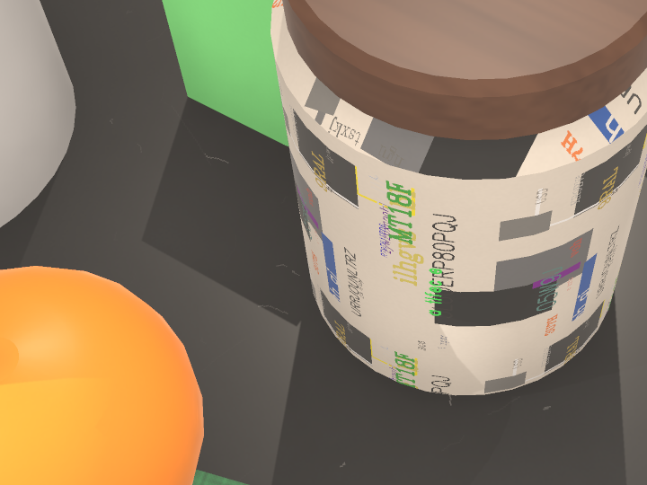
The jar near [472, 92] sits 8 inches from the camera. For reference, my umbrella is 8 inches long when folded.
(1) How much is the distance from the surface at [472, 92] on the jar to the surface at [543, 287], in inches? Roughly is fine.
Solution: 3 inches
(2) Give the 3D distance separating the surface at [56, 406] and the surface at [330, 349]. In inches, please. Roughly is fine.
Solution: 4 inches
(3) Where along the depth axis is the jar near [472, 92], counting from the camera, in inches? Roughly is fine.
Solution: 8 inches
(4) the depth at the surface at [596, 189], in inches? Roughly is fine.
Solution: 9 inches
